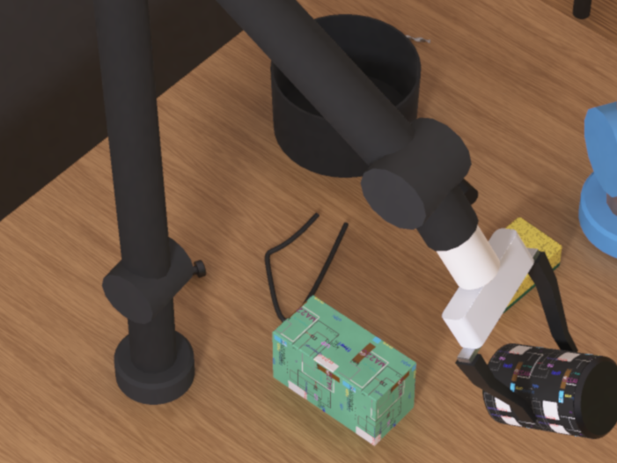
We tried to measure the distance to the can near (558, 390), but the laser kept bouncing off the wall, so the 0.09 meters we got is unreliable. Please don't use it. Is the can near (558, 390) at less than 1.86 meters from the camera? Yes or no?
No.

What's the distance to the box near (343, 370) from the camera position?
2.61 meters.

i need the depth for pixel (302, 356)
2.63 meters.

